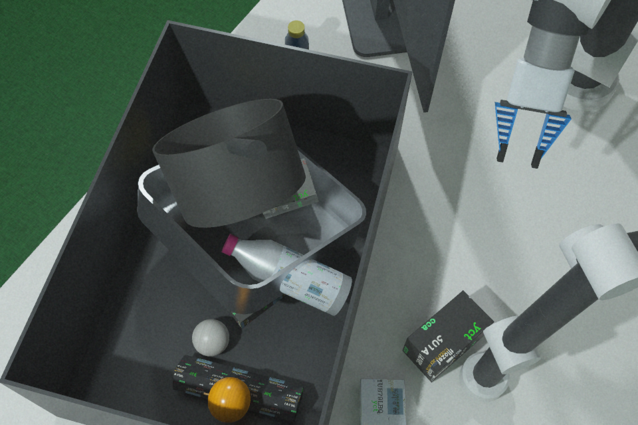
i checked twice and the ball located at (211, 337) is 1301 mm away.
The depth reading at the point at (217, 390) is 1201 mm.
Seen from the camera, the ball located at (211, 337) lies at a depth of 1301 mm.
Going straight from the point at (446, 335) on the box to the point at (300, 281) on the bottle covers 287 mm.
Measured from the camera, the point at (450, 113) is 1611 mm away.
